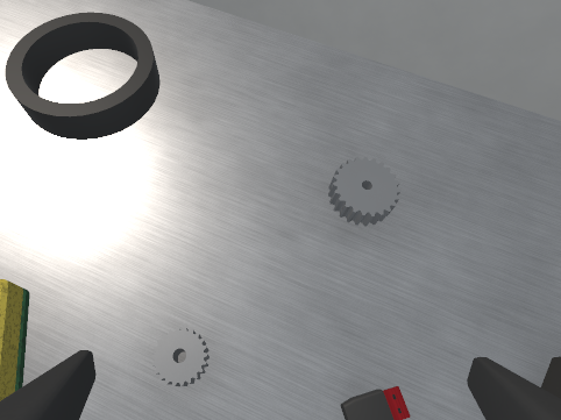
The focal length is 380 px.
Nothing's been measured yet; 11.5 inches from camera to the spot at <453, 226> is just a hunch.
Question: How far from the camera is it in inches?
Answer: That's 9.7 inches.

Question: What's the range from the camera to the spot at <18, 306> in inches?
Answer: 7.4 inches or so.

